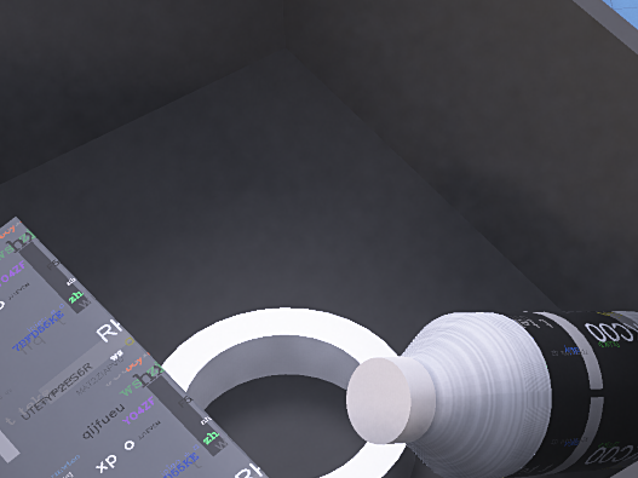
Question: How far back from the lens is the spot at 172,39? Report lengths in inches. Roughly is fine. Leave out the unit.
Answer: 42

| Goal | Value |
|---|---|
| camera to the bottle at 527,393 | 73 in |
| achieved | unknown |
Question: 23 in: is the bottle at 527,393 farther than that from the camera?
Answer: yes

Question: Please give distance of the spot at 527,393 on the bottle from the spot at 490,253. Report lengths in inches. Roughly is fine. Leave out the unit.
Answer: 7

